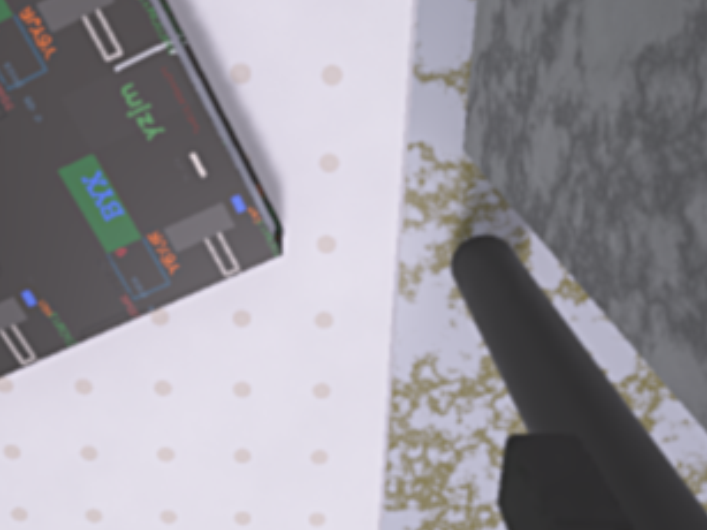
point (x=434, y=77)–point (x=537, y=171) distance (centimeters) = 27.8
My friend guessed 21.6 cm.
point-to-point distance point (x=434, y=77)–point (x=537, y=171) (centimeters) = 27.8
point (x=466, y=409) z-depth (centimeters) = 106
